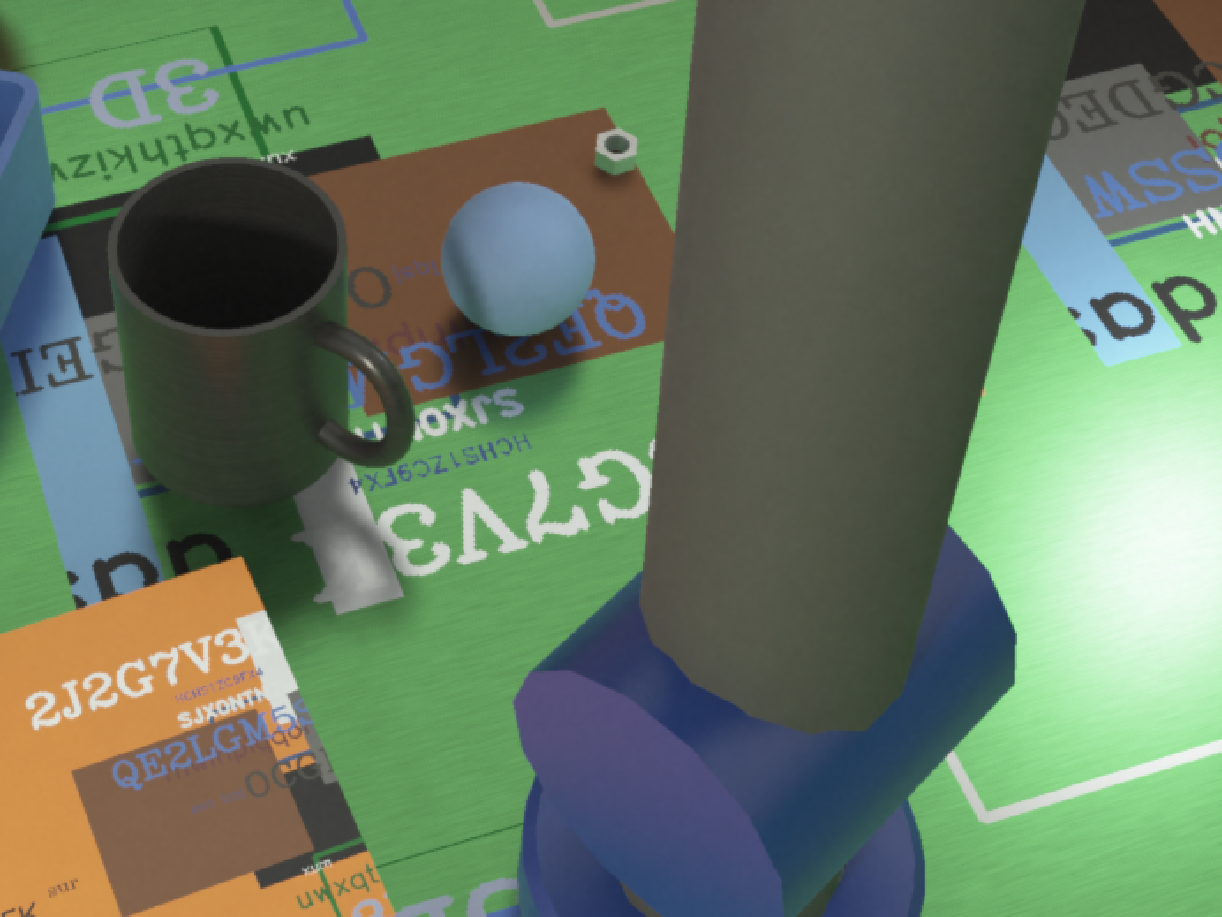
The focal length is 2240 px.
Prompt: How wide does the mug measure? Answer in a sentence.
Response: The width across the mug works out to 81 mm.

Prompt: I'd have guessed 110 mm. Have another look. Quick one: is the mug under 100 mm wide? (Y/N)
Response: Y

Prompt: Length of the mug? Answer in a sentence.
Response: The overall length of the mug works out to 122 mm.

